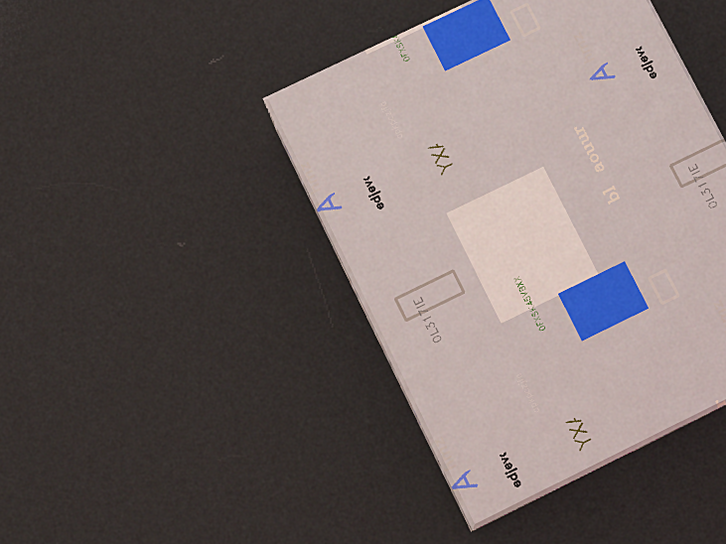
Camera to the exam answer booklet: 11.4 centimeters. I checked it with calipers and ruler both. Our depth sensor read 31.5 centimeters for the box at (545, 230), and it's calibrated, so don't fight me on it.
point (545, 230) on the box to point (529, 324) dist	1.8 centimeters.
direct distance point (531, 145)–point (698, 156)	3.1 centimeters.
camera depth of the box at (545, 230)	31.5 centimeters.
